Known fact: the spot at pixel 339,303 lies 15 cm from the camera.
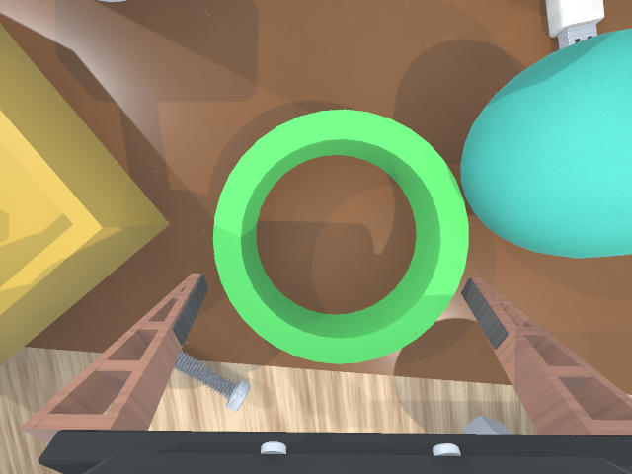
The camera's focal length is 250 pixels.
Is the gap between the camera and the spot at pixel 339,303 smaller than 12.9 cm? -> No.
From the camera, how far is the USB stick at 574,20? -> 12.7 cm.
